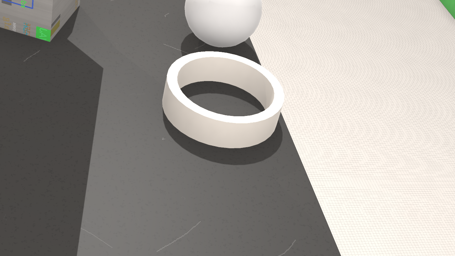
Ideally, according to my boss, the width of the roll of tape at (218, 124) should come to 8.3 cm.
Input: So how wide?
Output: 8.9 cm.
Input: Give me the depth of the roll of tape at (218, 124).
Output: 54.8 cm.
